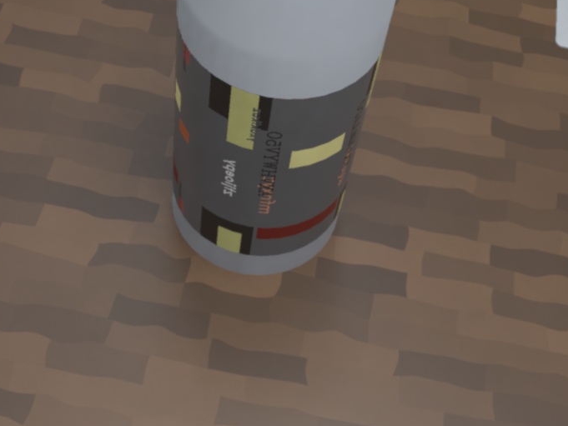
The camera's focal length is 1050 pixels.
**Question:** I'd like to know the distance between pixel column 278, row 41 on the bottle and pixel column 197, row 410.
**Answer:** 14.6 cm.

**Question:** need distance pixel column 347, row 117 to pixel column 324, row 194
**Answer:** 4.4 cm.

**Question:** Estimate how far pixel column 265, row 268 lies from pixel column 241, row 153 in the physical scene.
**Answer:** 7.4 cm.

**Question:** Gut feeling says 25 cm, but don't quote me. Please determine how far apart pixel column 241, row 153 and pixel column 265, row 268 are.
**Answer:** 7.4 cm.

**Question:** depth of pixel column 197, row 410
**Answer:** 37.7 cm.

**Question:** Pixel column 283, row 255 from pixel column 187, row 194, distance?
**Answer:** 4.3 cm.

